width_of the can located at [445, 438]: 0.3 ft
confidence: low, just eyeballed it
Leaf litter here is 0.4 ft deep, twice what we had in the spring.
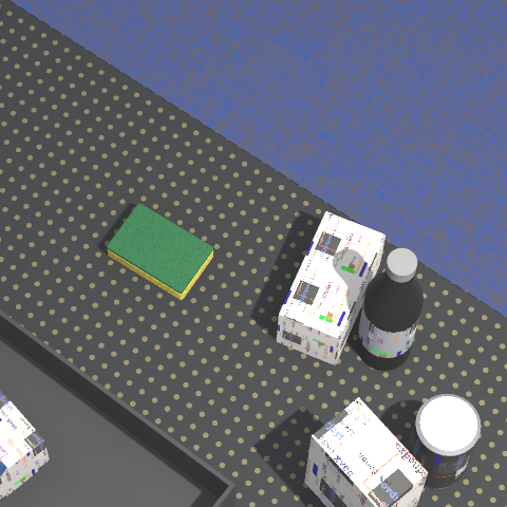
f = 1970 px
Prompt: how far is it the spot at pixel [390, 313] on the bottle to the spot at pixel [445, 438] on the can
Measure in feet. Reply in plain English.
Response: Measured point to point, the spot at pixel [390, 313] on the bottle and the spot at pixel [445, 438] on the can are 0.5 ft apart.

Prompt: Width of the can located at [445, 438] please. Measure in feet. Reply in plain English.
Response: The width across the can located at [445, 438] works out to 0.2 ft.

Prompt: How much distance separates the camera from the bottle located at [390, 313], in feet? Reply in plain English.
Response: Along the camera's viewing axis, the bottle located at [390, 313] is 6.6 ft out.

